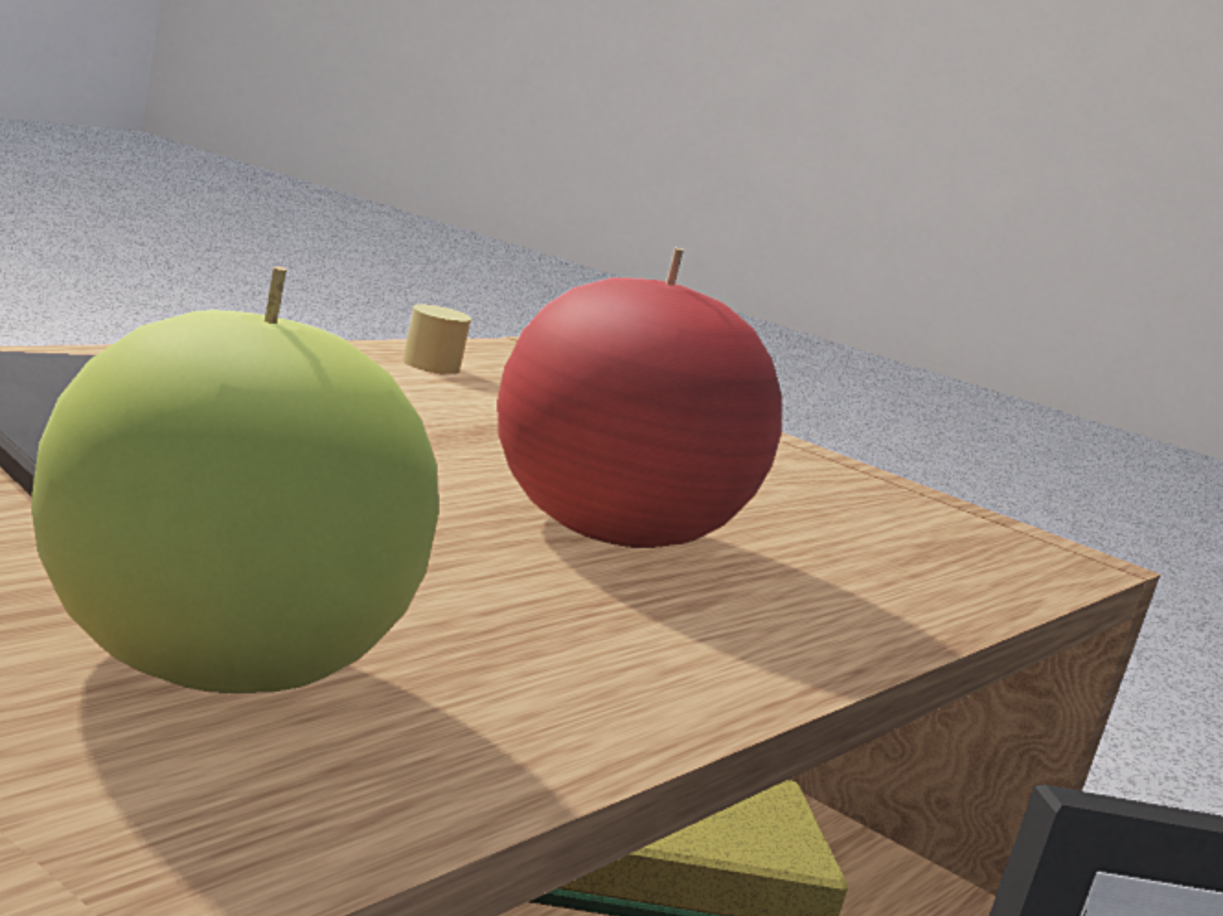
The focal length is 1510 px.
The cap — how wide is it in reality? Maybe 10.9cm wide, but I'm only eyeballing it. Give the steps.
Distance from the camera ≈ 58.8 cm
Endpoints: (409, 334), (463, 345)
Apparent size = √((463 - 409)² + (345 - 334)²) = 55 px
Actual size = distance from the camera × apparent size / focal length = 58.8 × 55 / 1510 = 2.1 cm
